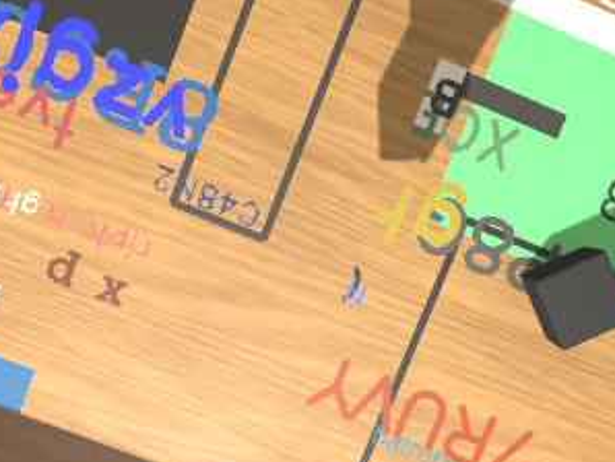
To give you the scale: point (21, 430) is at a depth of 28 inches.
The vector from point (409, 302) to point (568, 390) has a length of 2 inches.
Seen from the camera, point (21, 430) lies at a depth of 28 inches.
